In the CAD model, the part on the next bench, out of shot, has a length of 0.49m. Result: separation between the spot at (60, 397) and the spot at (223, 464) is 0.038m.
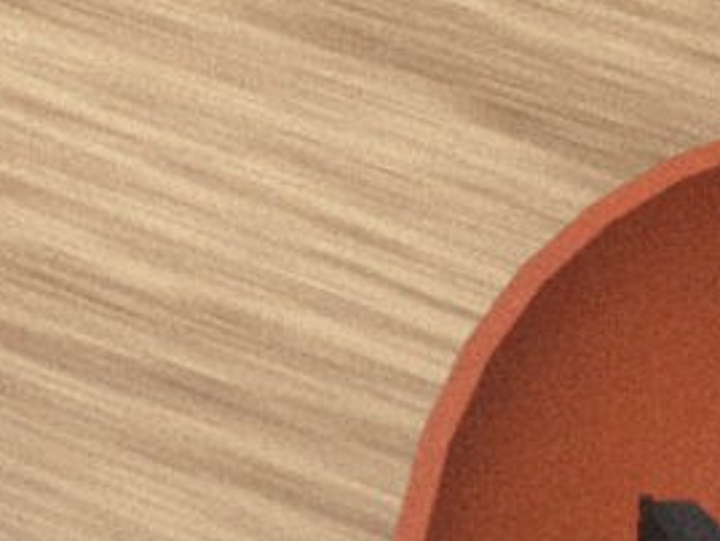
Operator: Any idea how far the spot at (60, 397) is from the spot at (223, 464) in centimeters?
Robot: 3.8 centimetres.
